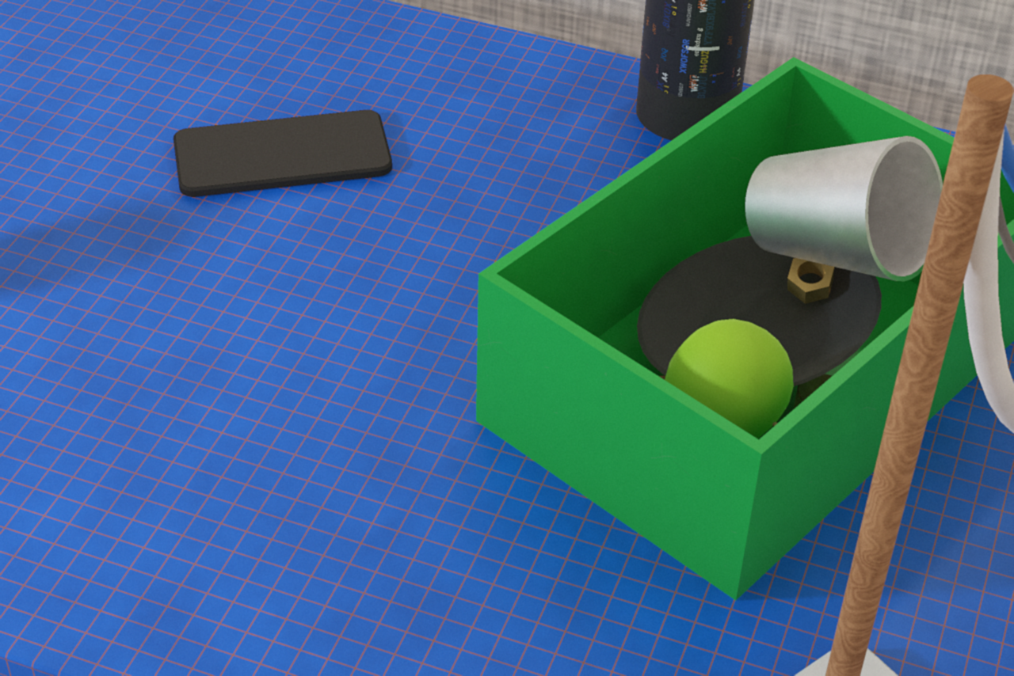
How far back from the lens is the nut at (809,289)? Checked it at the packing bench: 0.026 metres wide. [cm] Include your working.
Actual size = 2.6 cm (given)
Edge pixels: (788, 277), (830, 287)
Size in the image = √((830 − 788)² + (287 − 277)²) = 43 px
Focal length ≈ 1820 px
Distance = focal length × actual size ÷ size in the image = 1820 × 2.6 ÷ 43 = 110.0 cm
